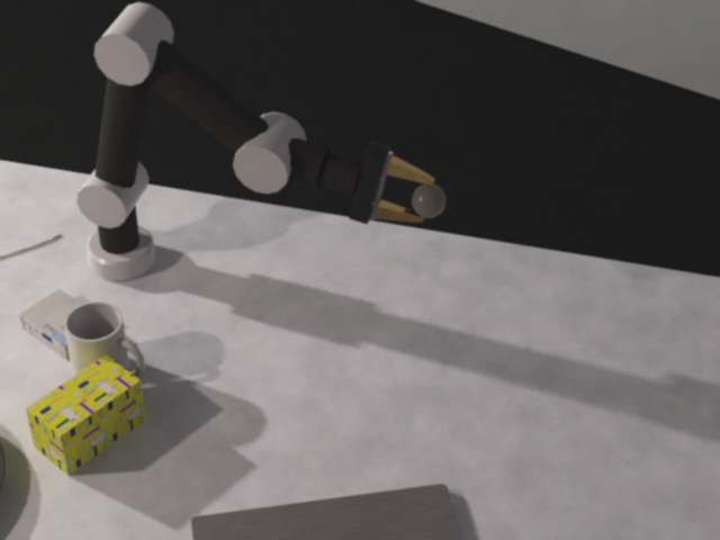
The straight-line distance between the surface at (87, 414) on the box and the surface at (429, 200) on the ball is 0.49 meters.
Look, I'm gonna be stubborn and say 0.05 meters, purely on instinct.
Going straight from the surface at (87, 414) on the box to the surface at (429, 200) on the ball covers 0.49 meters.
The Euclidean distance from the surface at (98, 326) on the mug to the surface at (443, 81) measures 2.14 meters.
